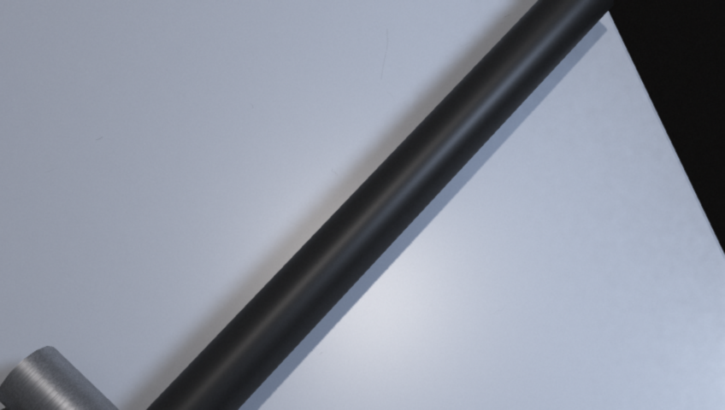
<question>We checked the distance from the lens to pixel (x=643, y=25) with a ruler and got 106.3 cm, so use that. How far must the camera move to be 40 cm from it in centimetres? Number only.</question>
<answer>66.3</answer>
